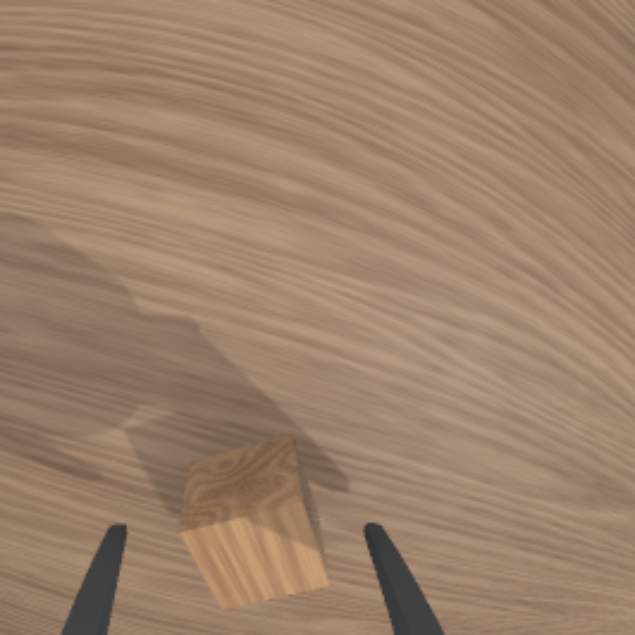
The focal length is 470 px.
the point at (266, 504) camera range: 0.113 meters
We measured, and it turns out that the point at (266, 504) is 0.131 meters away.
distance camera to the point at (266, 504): 0.131 meters
